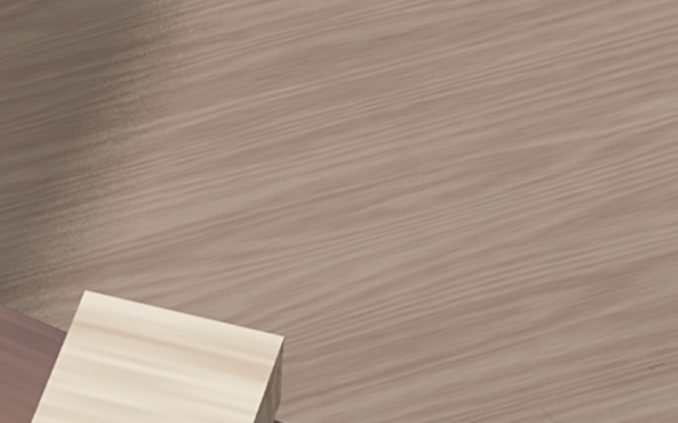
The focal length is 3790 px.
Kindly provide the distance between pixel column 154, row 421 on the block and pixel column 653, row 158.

29.8 centimetres

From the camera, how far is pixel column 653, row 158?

97.9 centimetres

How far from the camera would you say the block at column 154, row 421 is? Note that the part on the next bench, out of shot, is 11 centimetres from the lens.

70.9 centimetres

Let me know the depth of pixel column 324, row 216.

96.1 centimetres

